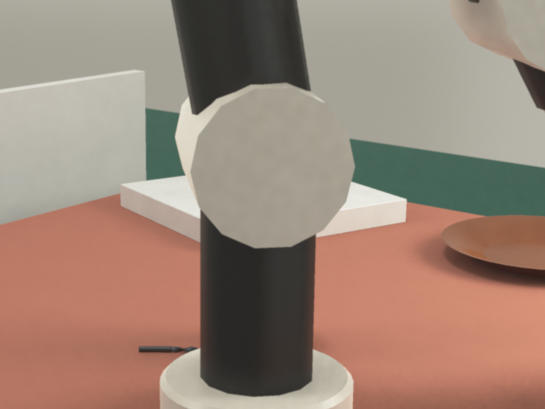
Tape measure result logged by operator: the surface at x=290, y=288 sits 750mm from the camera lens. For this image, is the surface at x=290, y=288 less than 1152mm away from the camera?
yes
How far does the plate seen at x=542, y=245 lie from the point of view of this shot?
Depth: 1230mm.
